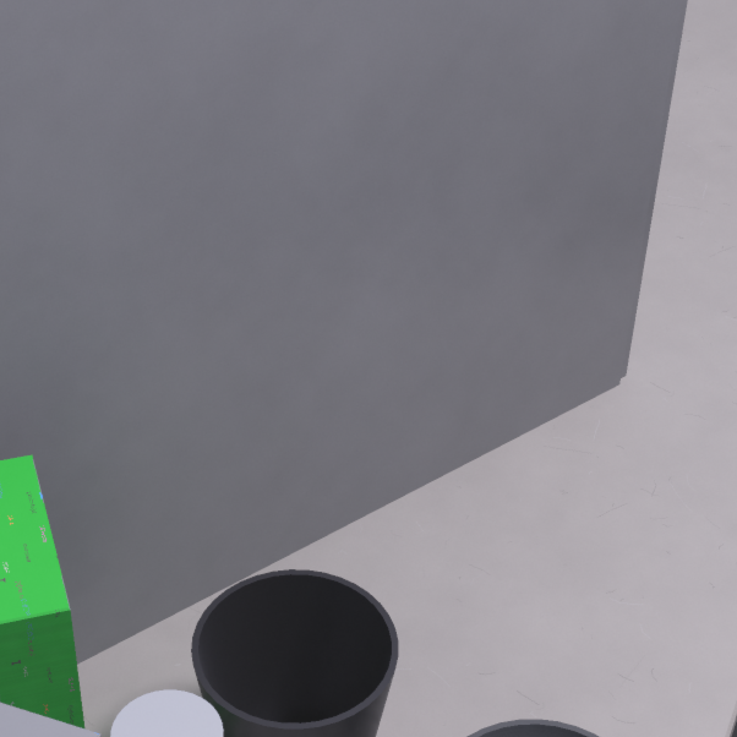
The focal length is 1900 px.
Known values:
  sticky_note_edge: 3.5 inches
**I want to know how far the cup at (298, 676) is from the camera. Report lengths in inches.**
~34.5 inches

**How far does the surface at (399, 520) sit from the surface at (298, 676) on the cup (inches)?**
~5.7 inches

